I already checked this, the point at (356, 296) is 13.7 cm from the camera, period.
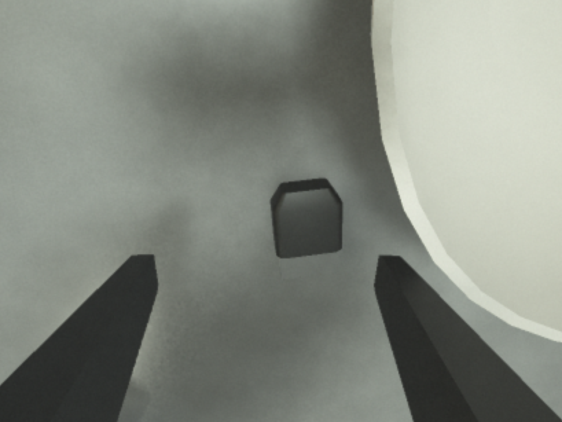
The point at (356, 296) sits 13.7 cm from the camera.
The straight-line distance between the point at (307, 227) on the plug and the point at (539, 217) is 6.1 cm.
